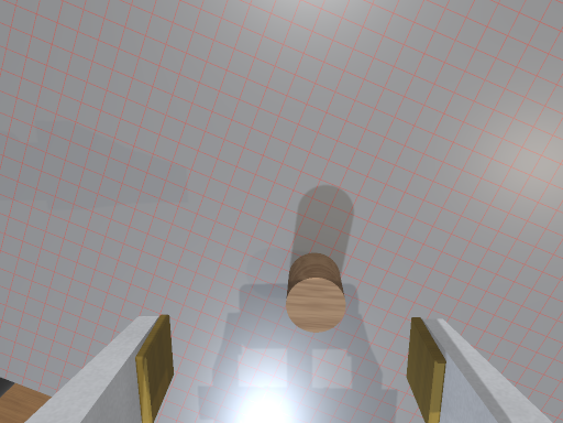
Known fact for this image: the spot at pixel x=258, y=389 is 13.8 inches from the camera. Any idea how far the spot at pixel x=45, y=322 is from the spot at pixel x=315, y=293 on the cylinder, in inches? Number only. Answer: 8.9
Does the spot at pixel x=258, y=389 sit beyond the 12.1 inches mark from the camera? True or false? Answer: True.
